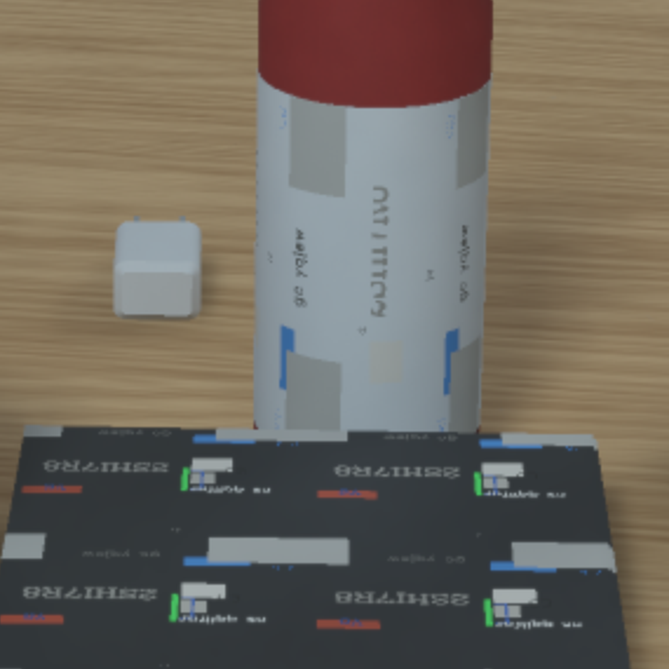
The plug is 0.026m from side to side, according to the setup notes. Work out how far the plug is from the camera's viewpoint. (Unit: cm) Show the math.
Physical size = 2.6 cm (as stated)
Opposite edges: (116, 267), (200, 267)
Size in pixels = 200 − 116 = 84 px
Focal length ≈ 4130 px
Depth = focal length × physical size / size in pixels = 4130 × 2.6 / 84 = 127.8 cm
